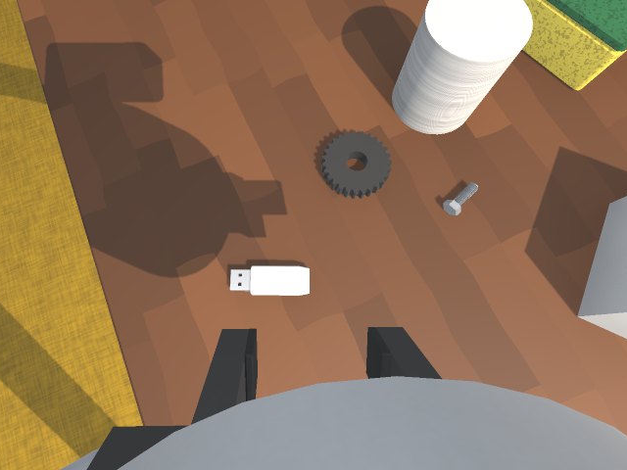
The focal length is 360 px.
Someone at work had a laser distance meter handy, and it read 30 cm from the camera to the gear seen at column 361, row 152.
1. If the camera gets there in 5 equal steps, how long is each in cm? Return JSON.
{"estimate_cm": 6}
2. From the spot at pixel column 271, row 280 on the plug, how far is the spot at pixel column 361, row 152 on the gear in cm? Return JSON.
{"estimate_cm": 13}
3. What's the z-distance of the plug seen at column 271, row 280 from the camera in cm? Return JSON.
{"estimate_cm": 27}
